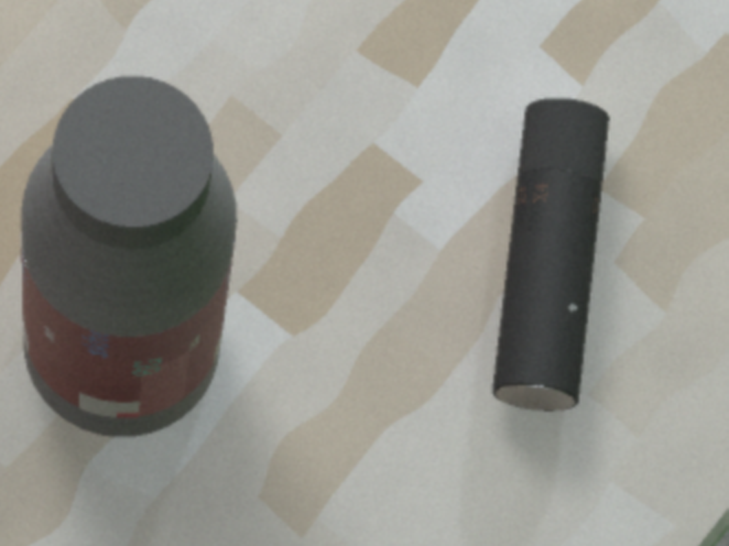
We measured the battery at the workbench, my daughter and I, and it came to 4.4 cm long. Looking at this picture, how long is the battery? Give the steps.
Real span ≈ 4.4 cm (as stated)
Answer: 4.4 cm
